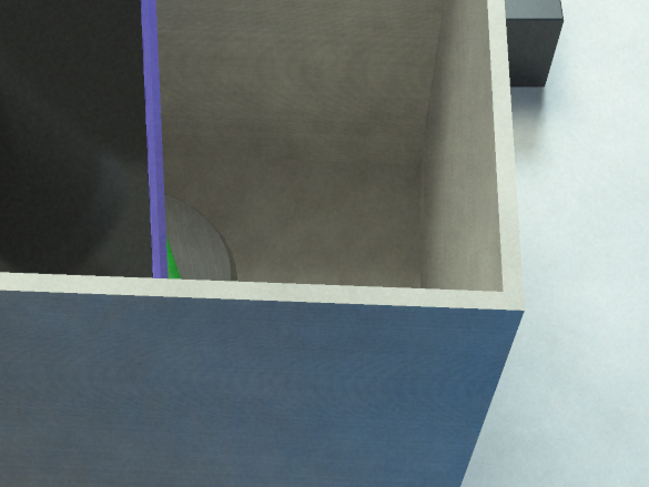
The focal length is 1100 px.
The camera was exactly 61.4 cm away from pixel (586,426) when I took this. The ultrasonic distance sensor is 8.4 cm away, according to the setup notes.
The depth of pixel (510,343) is 35.6 cm.
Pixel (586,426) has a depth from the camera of 61.4 cm.
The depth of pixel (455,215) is 48 cm.
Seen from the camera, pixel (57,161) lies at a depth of 48.2 cm.
